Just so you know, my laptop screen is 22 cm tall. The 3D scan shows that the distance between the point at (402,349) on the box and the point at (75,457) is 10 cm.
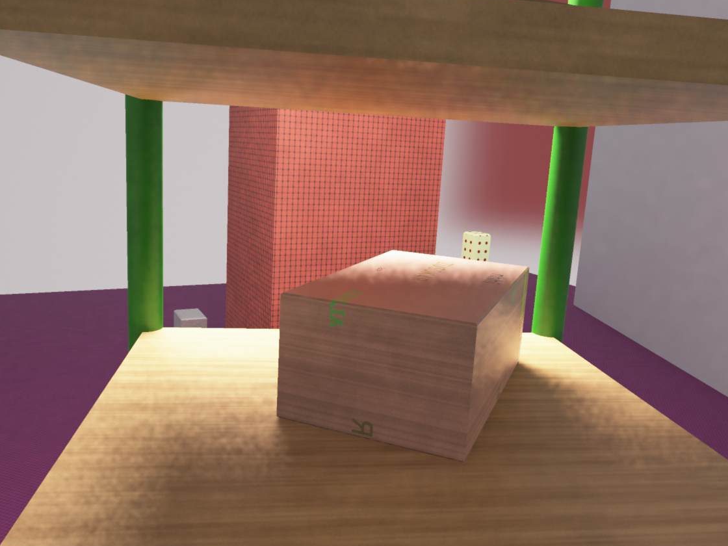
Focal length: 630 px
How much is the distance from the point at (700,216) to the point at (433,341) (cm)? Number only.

270.4

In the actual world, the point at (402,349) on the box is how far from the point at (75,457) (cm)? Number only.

10

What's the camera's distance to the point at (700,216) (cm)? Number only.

253.2

